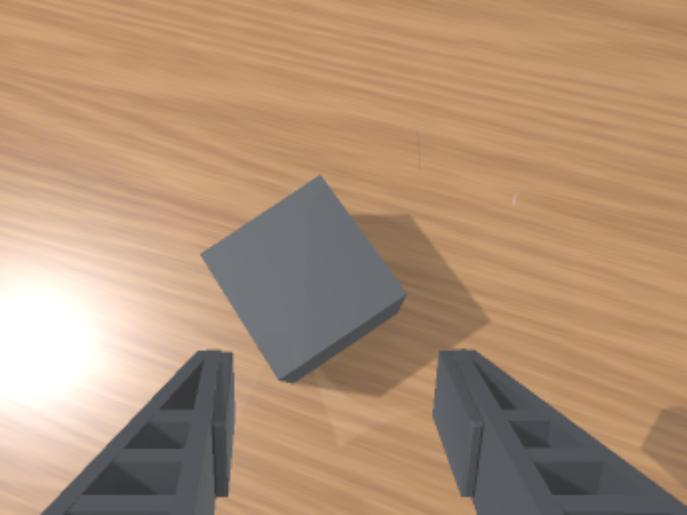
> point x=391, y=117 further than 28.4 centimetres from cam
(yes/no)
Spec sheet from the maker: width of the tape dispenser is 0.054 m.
no
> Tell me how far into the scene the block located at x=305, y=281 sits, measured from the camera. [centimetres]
about 17.4 centimetres
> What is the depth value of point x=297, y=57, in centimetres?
about 23.3 centimetres
